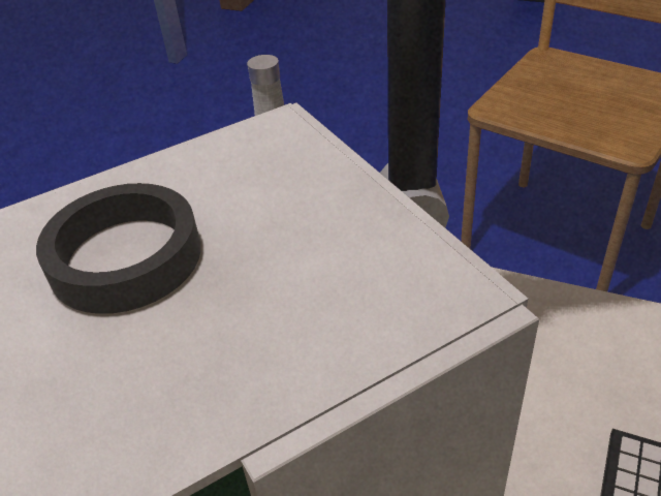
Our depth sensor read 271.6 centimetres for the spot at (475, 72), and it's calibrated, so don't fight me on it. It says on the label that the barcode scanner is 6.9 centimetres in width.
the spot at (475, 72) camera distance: 271.6 centimetres
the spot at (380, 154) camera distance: 234.7 centimetres
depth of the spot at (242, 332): 39.8 centimetres
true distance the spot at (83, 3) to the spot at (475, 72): 207.8 centimetres
